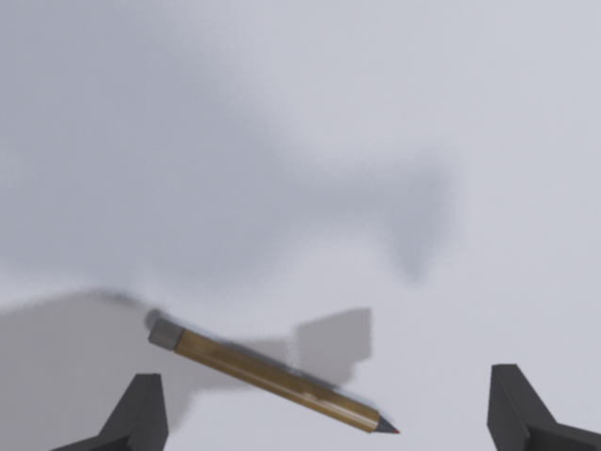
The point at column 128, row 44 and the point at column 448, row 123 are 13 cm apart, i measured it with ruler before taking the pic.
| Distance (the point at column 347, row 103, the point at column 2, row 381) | 20 cm. |
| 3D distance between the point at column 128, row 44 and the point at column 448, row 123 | 13 cm. |
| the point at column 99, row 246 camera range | 26 cm. |
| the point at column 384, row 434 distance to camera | 30 cm. |
